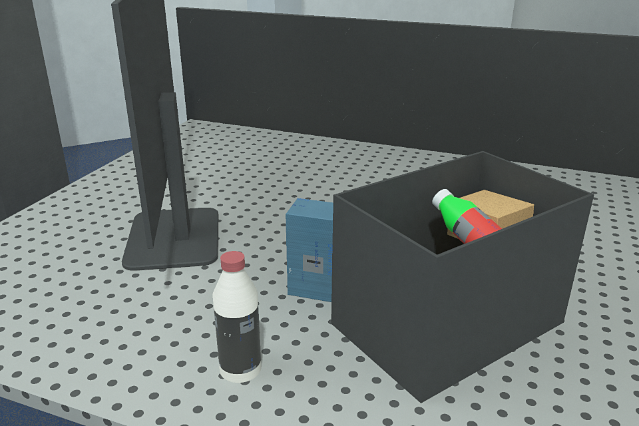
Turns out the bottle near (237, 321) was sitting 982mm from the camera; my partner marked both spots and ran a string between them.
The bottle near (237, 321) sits 982mm from the camera.
